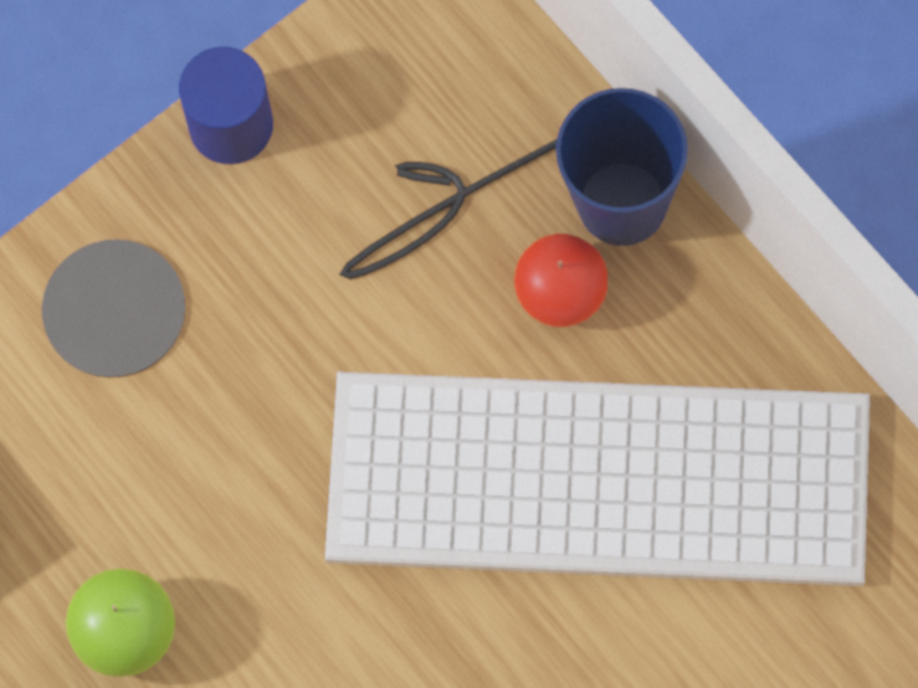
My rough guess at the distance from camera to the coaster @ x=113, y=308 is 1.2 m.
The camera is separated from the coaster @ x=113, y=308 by 3.3 m.
